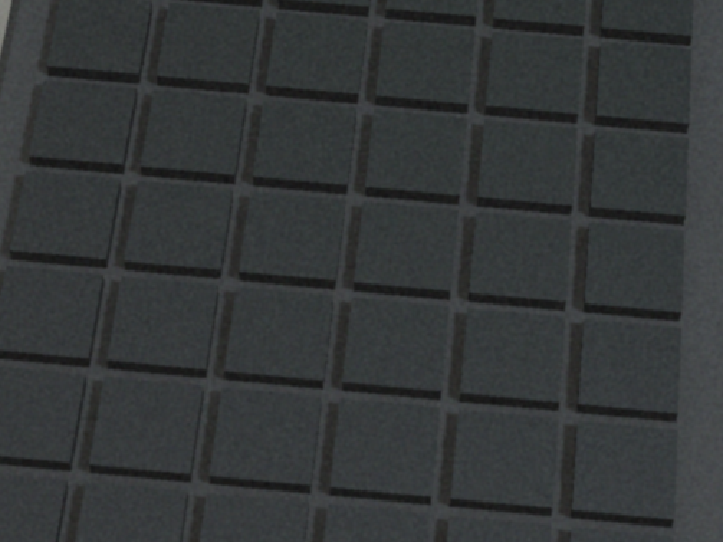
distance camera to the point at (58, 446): 40.9 centimetres
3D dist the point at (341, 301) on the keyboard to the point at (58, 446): 5.3 centimetres
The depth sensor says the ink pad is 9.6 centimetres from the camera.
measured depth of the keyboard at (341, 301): 42.8 centimetres
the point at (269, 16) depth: 45.9 centimetres
